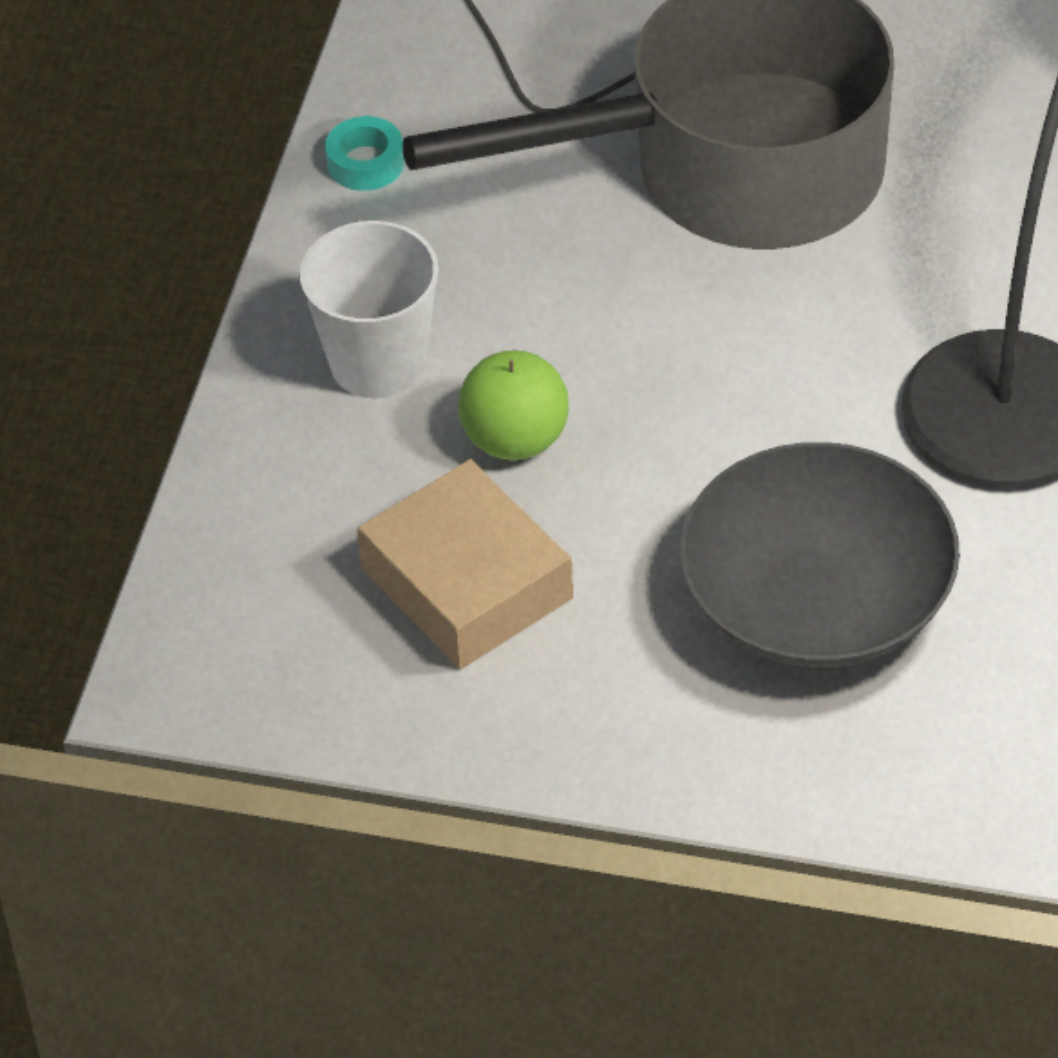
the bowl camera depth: 2.4 m
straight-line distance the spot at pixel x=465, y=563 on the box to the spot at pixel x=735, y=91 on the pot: 0.47 m
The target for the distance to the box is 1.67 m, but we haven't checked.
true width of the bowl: 0.17 m
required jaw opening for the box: 0.11 m
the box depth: 2.35 m
